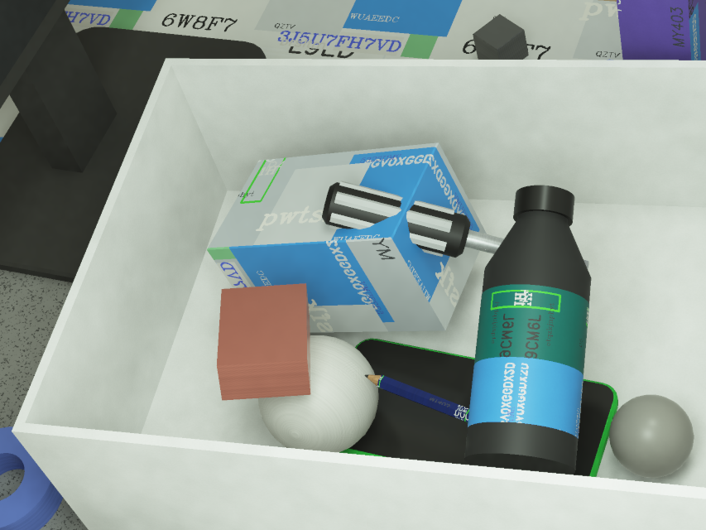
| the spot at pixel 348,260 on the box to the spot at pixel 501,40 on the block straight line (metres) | 0.25 |
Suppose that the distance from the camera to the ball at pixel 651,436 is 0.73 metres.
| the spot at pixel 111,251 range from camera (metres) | 0.8 |
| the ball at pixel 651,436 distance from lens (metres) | 0.73 |
